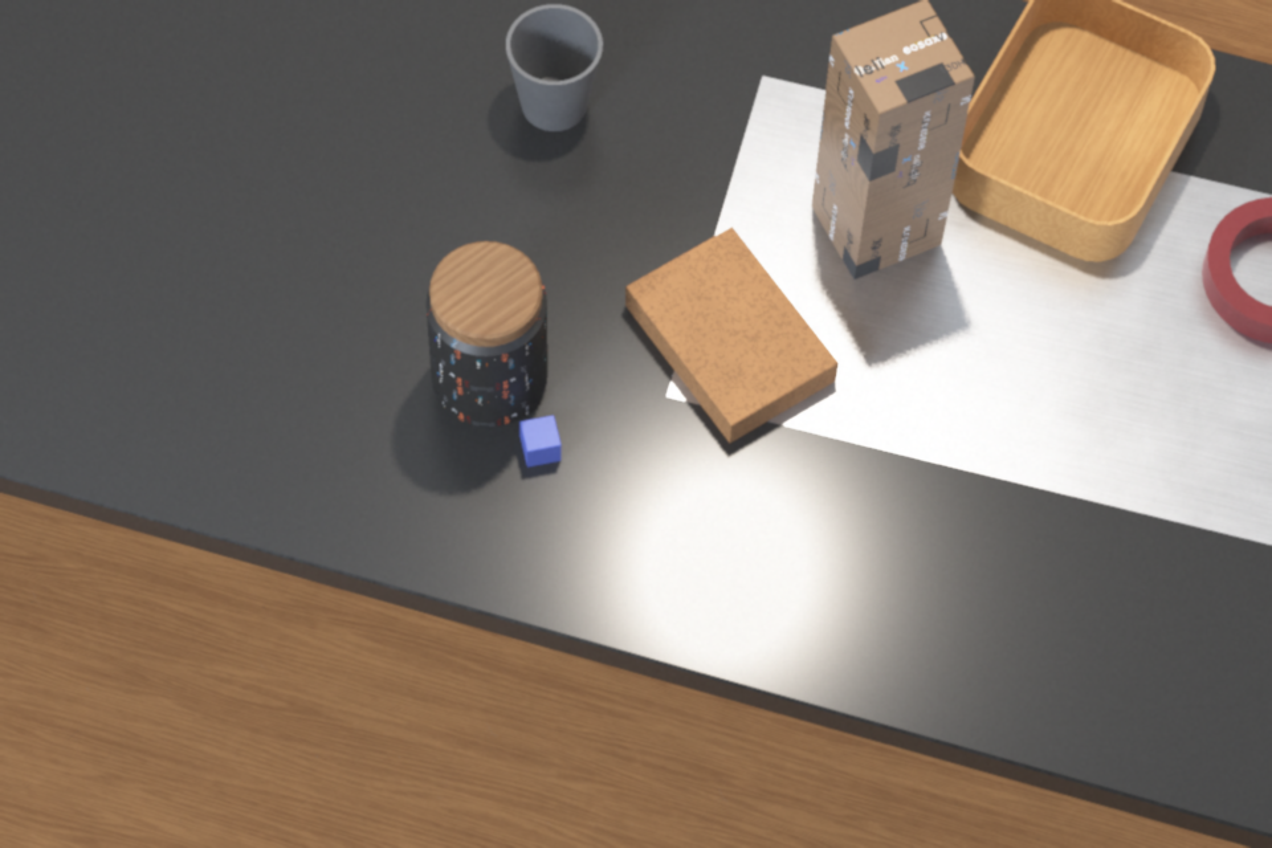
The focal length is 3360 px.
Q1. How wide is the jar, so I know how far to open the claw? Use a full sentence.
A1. The physical width of the jar comes out to 0.08 m.

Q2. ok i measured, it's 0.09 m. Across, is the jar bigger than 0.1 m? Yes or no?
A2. no

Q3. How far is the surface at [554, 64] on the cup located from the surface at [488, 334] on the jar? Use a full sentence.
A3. The straight-line distance between the surface at [554, 64] on the cup and the surface at [488, 334] on the jar is 0.35 m.

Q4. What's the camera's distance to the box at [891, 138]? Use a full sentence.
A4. The range from the camera to the box at [891, 138] is 2.55 m.

